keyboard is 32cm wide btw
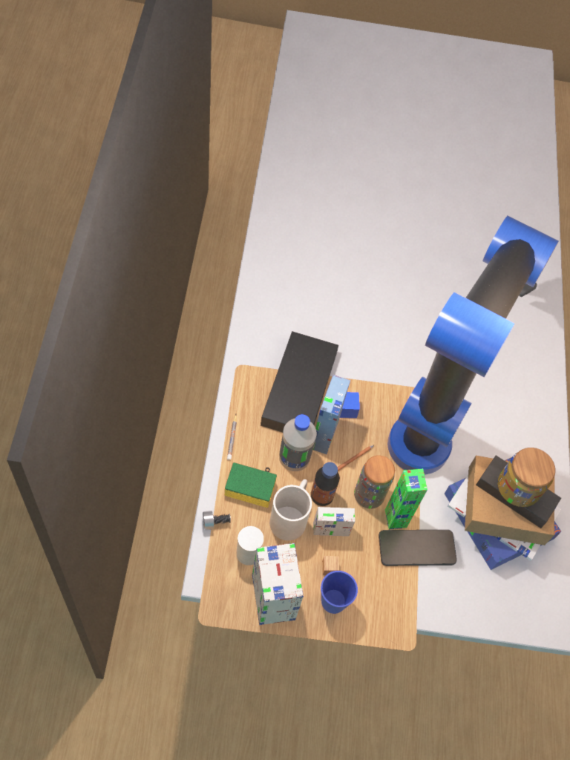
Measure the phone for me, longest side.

Roughly 15cm at its longest.

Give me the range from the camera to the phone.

About 188cm.

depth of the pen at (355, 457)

Looks like 197cm.

